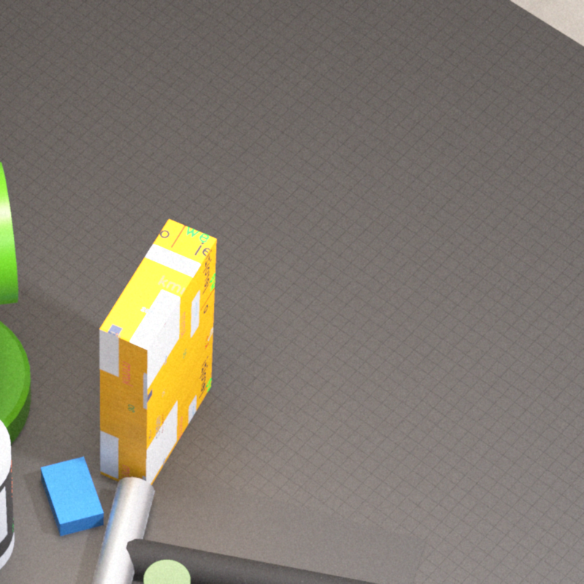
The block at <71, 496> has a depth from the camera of 2.7 m.
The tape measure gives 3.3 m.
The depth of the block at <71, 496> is 3.3 m.
